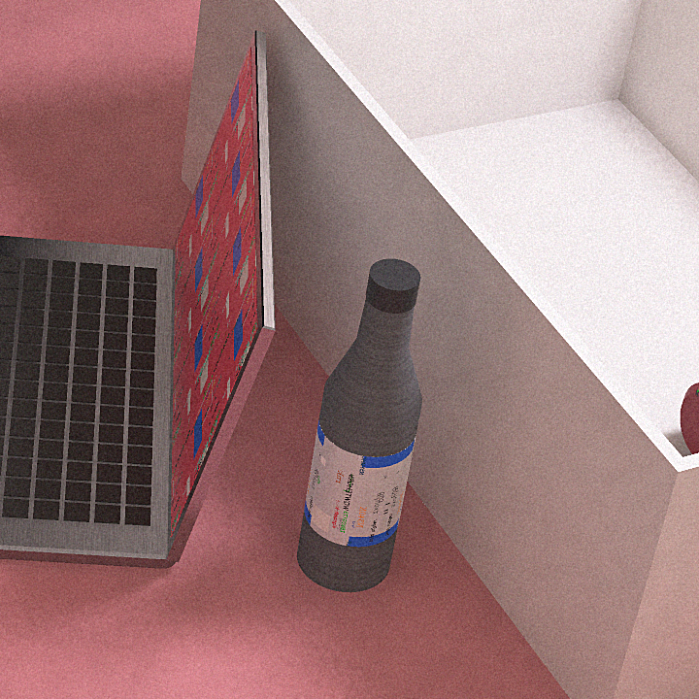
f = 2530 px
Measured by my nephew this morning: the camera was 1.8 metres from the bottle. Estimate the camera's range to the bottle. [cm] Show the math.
Distance = 180.0 cm (given)
No estimate is needed, so the answer is 180.0 cm.
